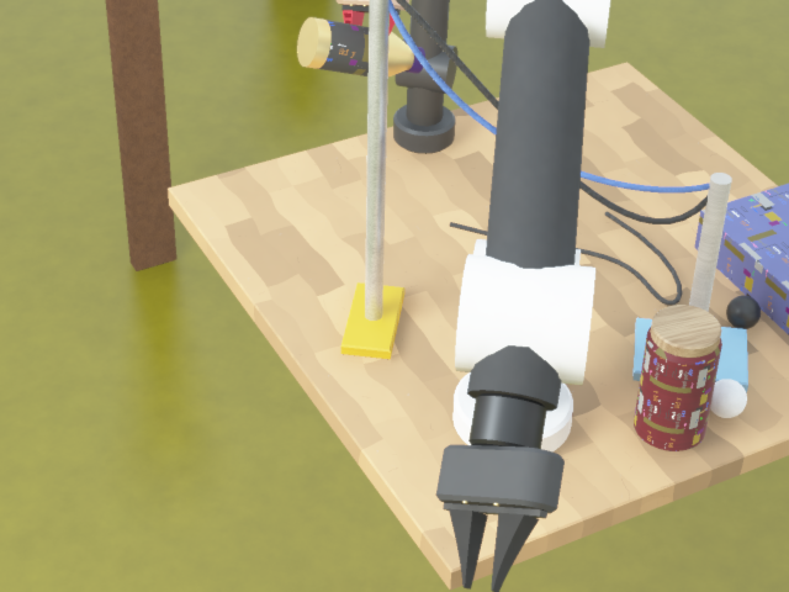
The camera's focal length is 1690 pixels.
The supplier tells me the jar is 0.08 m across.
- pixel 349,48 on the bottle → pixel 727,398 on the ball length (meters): 0.59
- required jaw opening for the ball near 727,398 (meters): 0.04
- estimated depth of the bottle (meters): 1.92
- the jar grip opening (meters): 0.08
